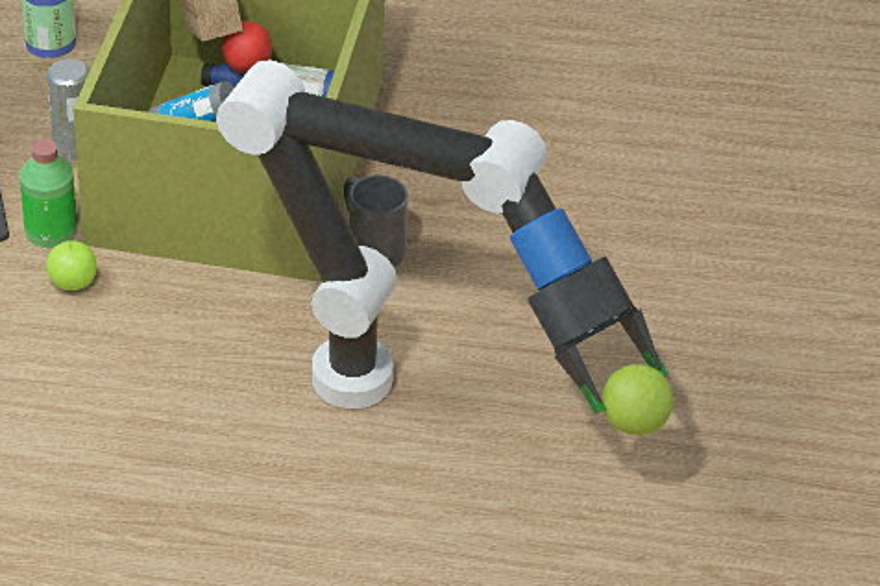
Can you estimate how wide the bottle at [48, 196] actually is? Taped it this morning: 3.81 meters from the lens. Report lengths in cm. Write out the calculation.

Depth ≈ 381.0 cm (given)
Edges: (21, 195), (72, 192)
Apparent size = sqrt((72 - 21)^2 + (195 - 192)^2) = 51 px
Focal length ≈ 2540 px
Real size = depth * apparent size / focal length = 381.0 * 51 / 2540 = 7.7 cm
